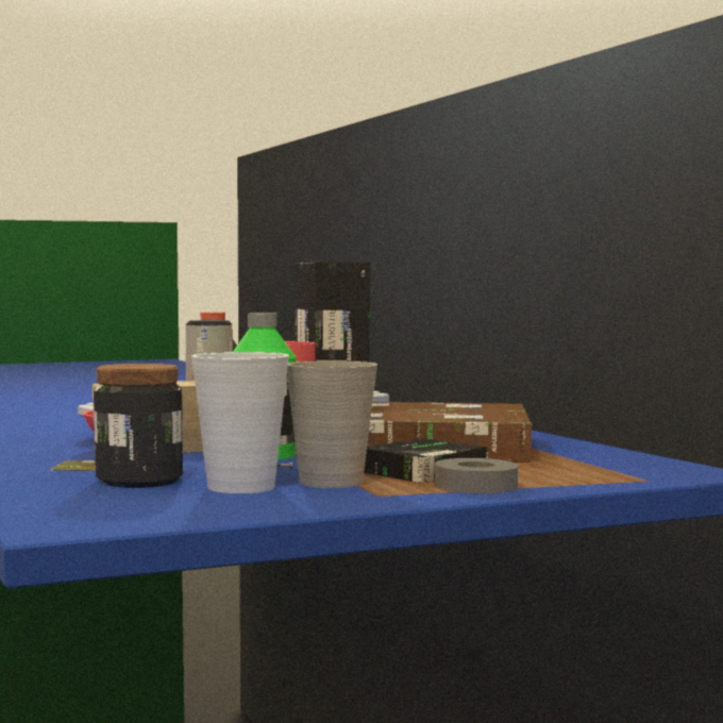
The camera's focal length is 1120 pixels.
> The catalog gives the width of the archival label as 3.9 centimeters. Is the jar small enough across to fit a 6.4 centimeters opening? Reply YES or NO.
NO.
